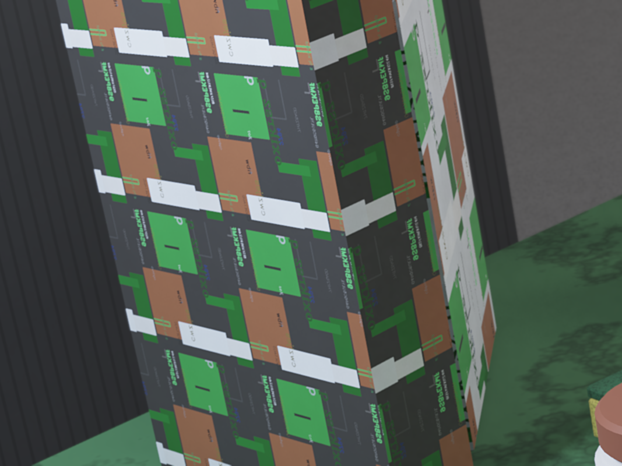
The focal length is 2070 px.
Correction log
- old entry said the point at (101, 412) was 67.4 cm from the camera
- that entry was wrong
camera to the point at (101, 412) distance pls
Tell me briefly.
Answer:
141.2 cm.
